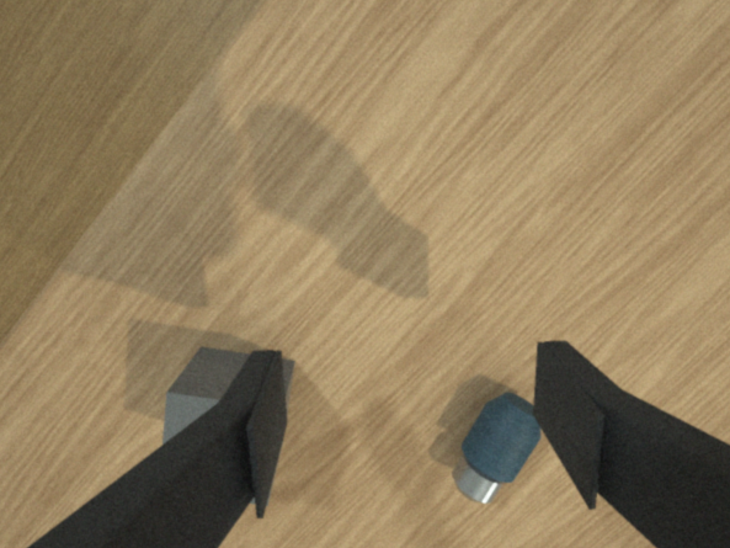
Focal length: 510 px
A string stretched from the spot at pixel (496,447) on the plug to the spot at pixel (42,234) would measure 46.5 inches.
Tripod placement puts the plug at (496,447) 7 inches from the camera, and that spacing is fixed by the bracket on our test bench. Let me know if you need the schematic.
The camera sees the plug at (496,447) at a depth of 7 inches.
